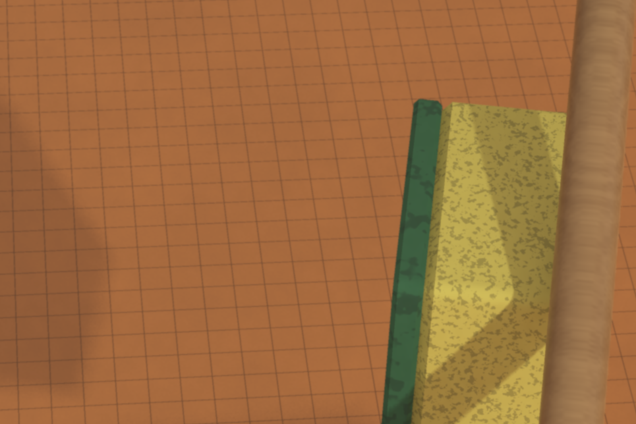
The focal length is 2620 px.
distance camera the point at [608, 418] 82.2 cm
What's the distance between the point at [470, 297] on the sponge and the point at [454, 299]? 0.3 cm
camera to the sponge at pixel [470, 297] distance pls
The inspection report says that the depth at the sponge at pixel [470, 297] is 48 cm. 48 cm
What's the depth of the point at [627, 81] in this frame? 48.8 cm
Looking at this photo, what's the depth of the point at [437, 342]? 48.8 cm
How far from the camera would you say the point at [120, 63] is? 89.8 cm
